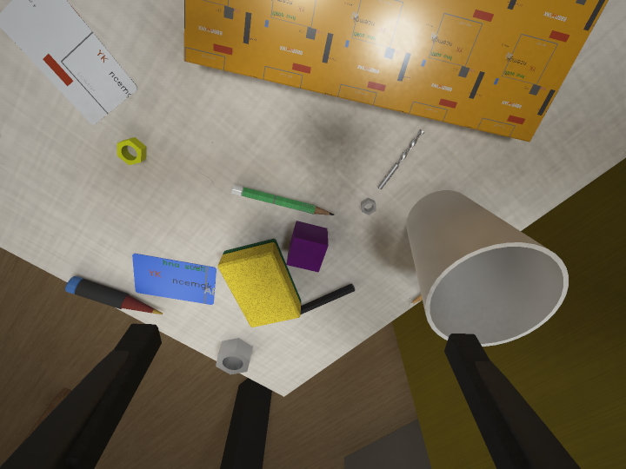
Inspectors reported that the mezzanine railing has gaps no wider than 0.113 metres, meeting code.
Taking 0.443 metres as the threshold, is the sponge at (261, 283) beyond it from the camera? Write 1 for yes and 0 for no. 0
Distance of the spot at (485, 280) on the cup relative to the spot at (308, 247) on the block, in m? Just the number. 0.154
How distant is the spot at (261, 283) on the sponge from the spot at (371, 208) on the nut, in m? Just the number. 0.129
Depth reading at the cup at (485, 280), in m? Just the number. 0.273
